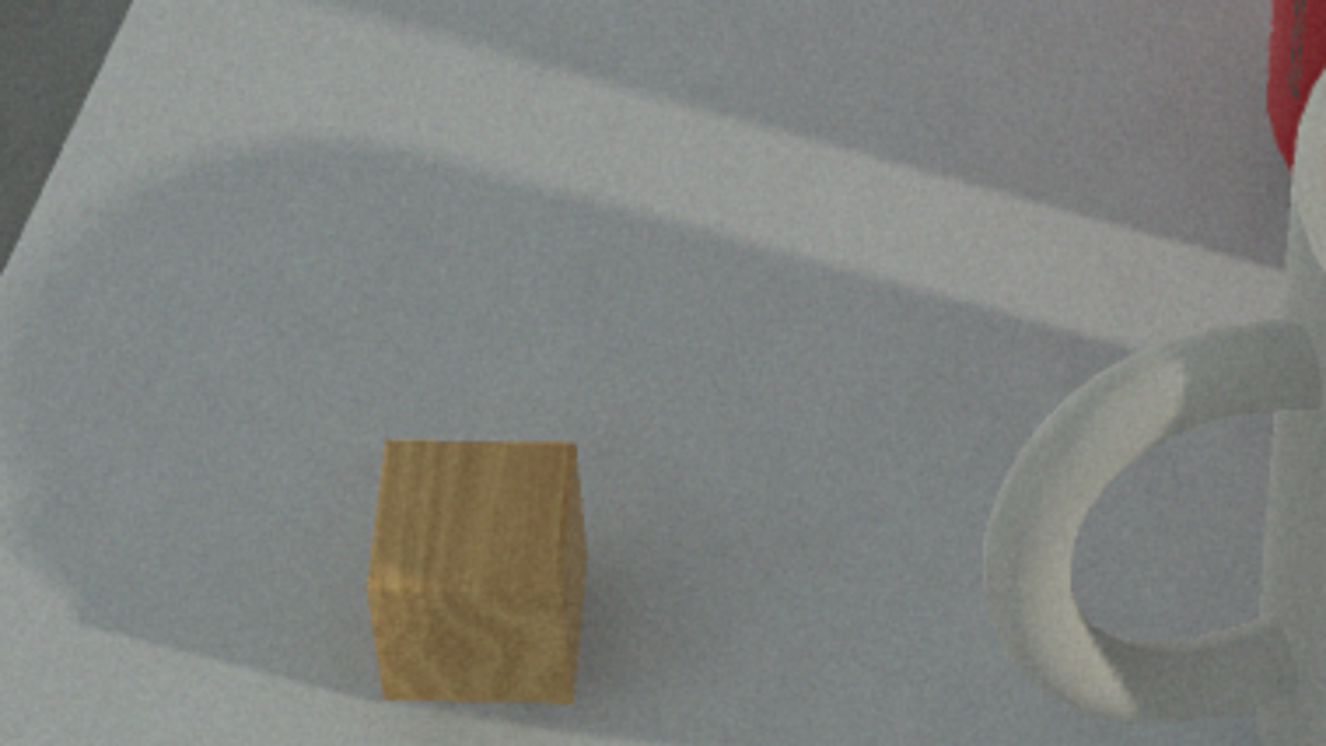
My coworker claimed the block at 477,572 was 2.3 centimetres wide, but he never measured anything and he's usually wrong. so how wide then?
2.6 centimetres
